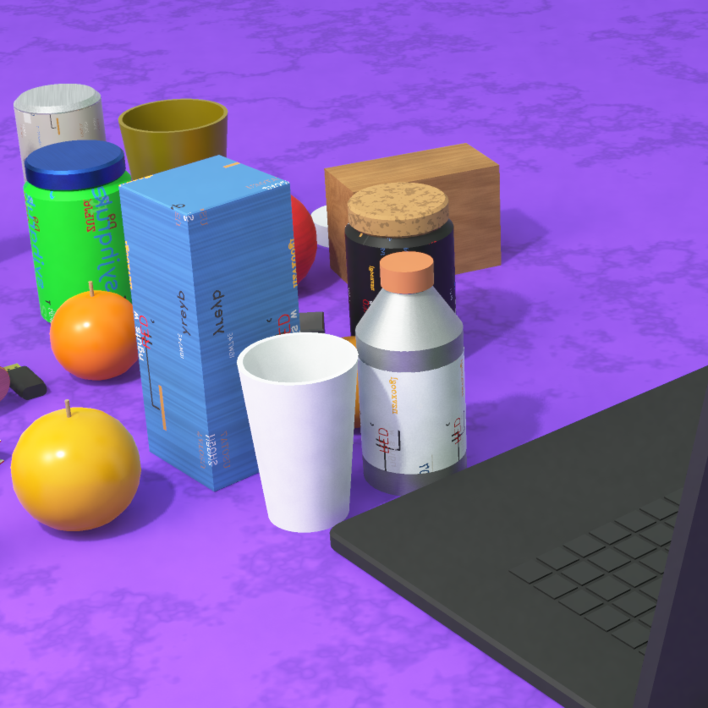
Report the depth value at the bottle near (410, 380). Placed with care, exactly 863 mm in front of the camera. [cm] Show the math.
Depth ≈ 86.3 cm (as stated)
Answer: 86.3 cm
